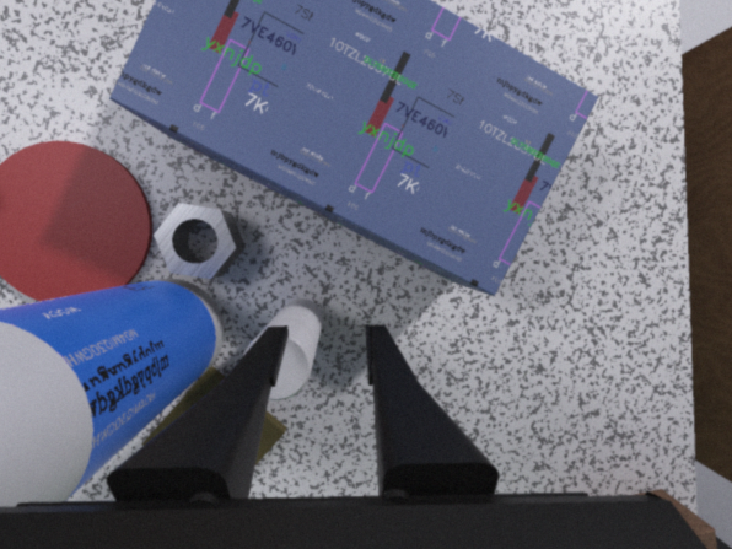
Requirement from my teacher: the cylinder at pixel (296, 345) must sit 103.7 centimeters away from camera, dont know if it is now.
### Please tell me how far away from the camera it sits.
13.3 centimeters

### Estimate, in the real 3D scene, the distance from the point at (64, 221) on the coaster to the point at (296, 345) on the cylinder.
17.3 centimeters

